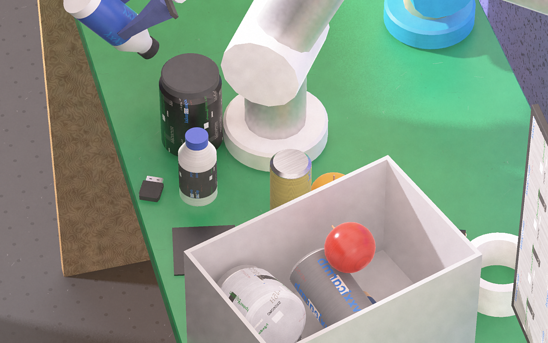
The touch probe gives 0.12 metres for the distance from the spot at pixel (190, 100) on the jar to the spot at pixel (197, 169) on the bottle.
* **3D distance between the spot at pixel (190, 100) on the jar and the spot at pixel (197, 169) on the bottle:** 0.12 metres
